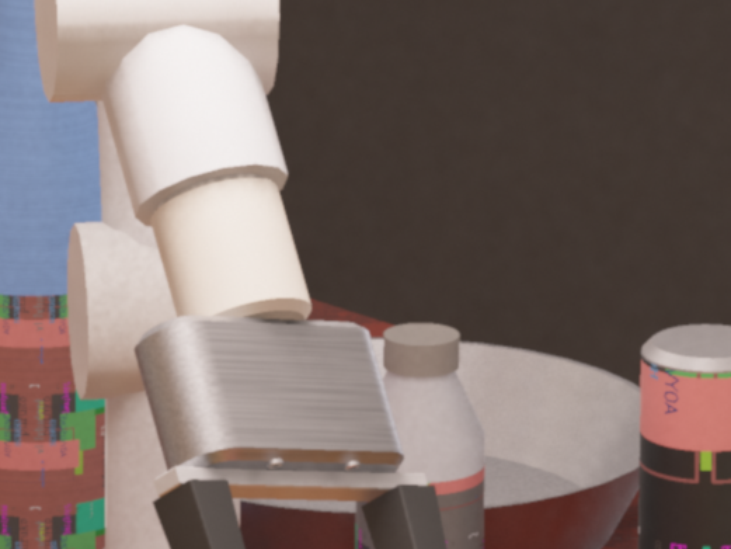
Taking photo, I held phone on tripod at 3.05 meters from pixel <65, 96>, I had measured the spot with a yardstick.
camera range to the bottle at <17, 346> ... 3.78 meters
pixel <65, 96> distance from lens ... 3.05 meters
